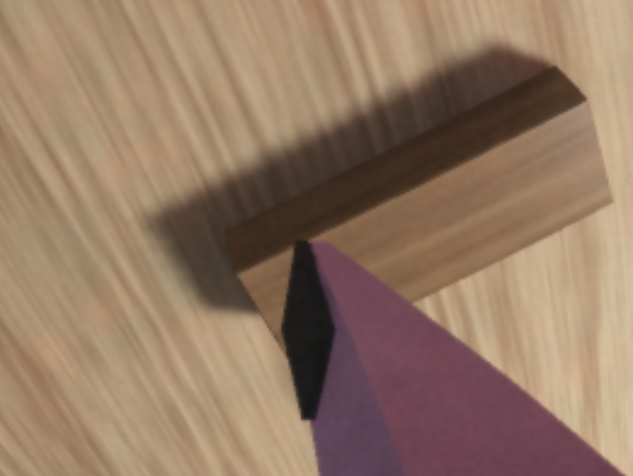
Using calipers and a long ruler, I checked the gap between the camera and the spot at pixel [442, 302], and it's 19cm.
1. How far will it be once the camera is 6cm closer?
13cm
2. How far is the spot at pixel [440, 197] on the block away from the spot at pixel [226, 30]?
4.4cm
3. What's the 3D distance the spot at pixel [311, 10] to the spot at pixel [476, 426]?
8.7cm
